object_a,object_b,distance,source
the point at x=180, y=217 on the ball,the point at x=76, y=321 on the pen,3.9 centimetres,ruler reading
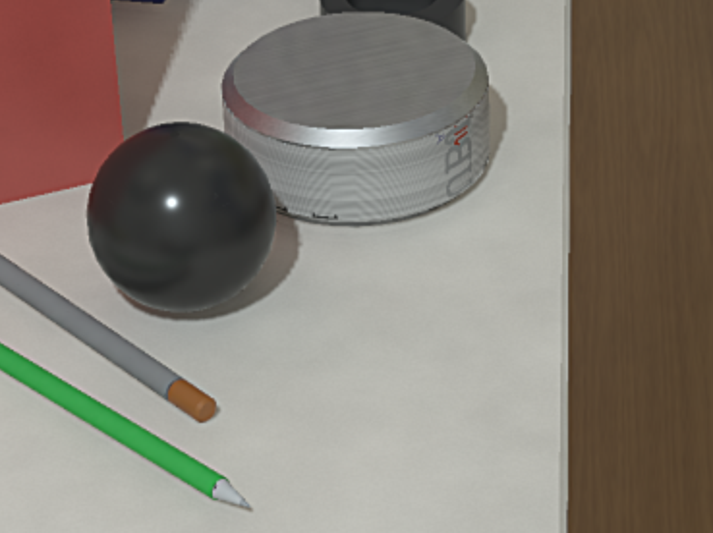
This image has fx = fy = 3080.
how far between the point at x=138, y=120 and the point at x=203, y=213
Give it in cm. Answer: 11.2 centimetres
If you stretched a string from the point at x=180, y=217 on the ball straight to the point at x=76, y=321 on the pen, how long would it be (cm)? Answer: I'll go with the given 3.9 centimetres.
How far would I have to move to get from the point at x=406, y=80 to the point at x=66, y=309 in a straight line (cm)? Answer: I get 10.7 centimetres.
